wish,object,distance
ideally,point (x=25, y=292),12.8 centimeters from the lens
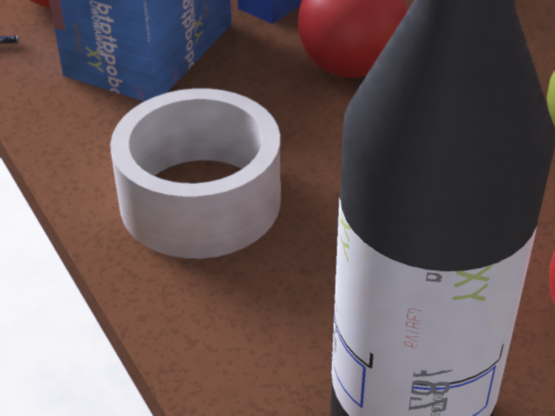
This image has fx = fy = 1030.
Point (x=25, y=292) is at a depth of 176.6 centimeters.
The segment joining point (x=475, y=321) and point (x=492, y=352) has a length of 2.9 centimeters.
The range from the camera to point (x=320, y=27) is 66.6 centimeters.
